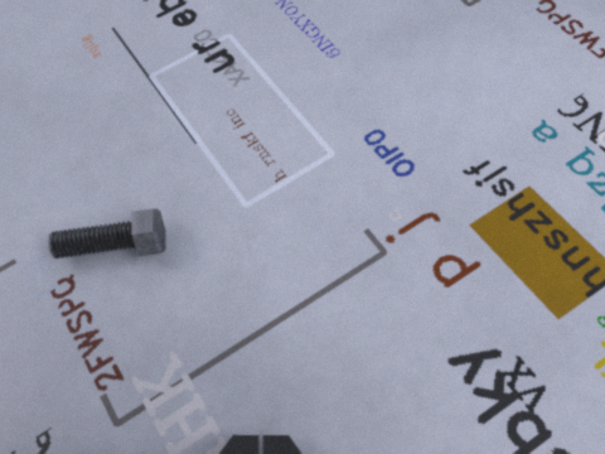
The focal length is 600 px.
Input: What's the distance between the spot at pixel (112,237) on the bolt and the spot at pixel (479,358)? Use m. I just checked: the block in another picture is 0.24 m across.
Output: 0.101 m.
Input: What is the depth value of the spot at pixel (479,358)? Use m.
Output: 0.152 m.
